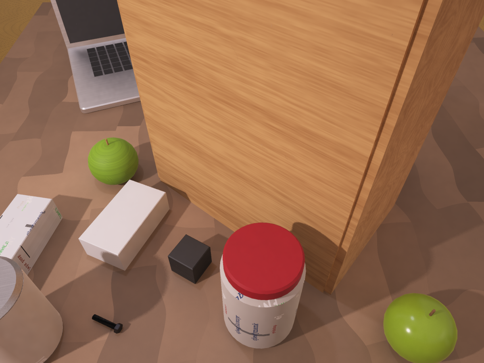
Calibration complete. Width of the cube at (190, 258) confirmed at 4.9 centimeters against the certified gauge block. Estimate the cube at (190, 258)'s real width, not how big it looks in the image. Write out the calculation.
Actual span = 4.9 cm, as given
Answer: 4.9 cm
